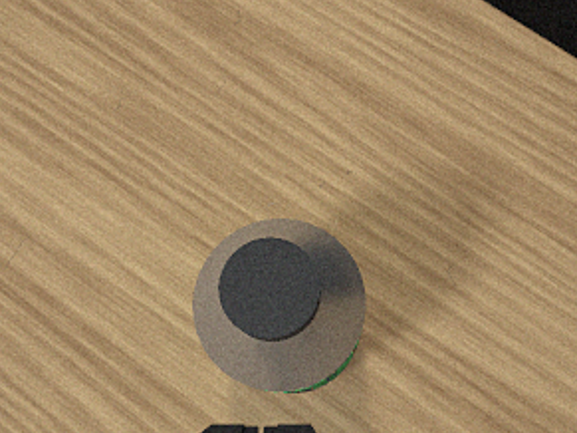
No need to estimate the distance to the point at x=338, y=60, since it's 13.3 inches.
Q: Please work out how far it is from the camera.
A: 13.3 inches
